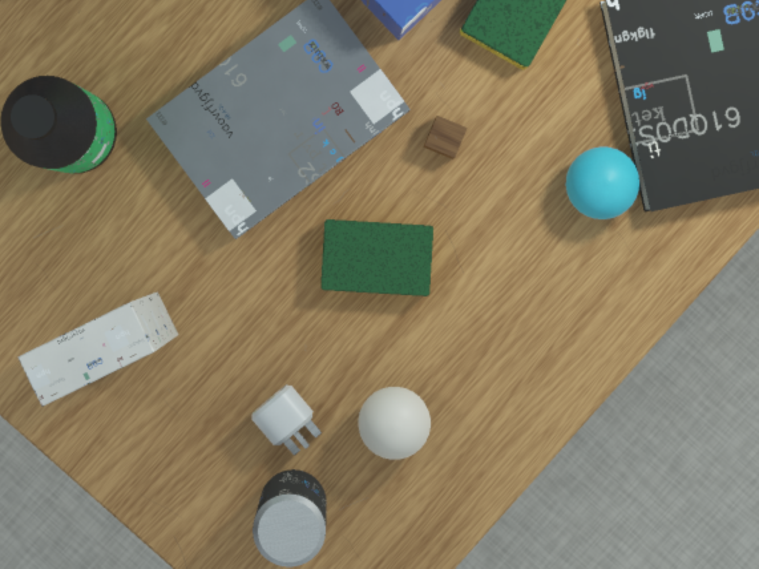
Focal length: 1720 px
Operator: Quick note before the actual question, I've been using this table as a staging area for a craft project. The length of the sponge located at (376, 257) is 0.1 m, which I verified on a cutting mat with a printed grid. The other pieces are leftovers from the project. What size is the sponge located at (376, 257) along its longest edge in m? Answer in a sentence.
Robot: The stated value is 0.1 m.
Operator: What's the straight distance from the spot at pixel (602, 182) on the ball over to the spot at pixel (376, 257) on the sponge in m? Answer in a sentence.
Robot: I get 0.22 m.
